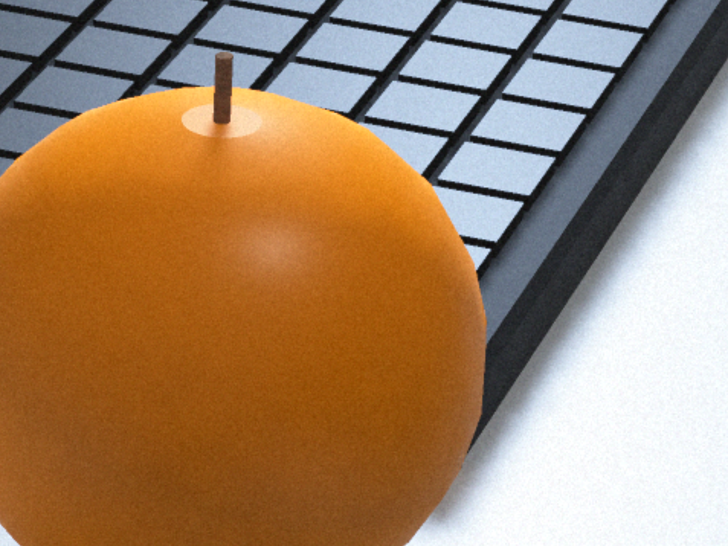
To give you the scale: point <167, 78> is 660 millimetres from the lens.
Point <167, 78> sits 660 millimetres from the camera.
